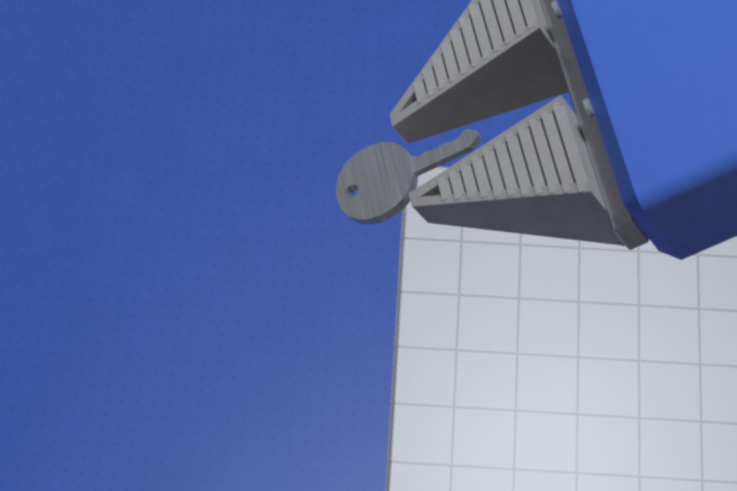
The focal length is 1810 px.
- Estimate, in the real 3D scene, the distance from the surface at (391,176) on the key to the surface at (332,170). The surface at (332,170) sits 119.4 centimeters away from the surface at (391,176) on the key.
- According to the information above, 119.4 centimeters.
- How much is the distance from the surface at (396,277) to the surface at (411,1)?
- It comes to 30 centimeters.
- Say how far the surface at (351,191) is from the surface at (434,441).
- 32.5 centimeters
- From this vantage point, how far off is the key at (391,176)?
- The camera is 51.2 centimeters from the key at (391,176).
